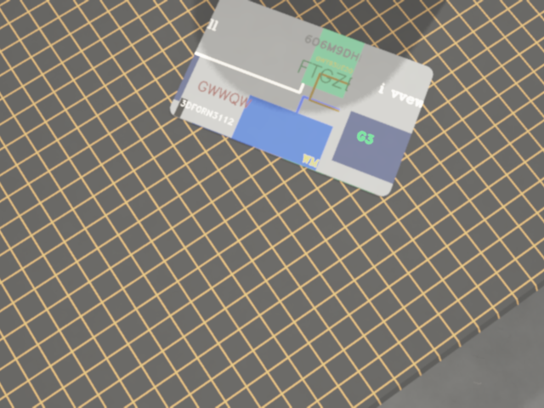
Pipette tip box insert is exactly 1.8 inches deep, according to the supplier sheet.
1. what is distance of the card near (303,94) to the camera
9.8 inches.
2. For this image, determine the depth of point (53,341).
8.8 inches.
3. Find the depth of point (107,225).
9.2 inches.
